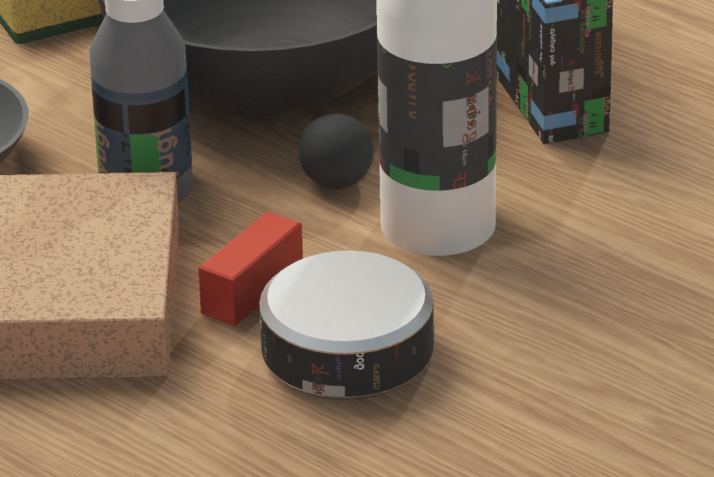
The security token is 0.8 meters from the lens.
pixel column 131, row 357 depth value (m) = 1.6
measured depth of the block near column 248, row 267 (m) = 1.6
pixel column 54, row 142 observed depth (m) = 1.8
